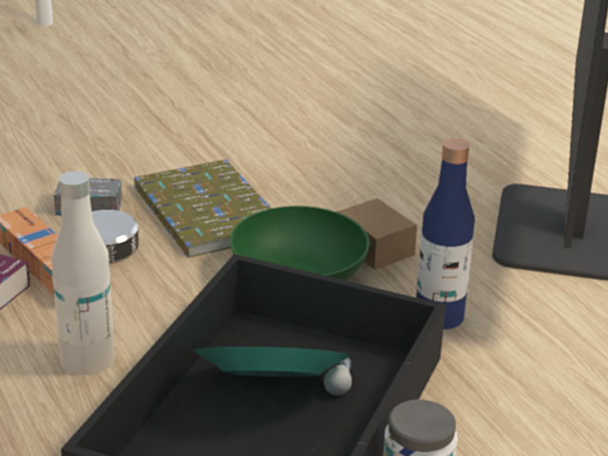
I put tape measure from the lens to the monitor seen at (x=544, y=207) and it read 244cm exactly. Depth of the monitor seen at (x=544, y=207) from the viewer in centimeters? The answer is 244 cm.
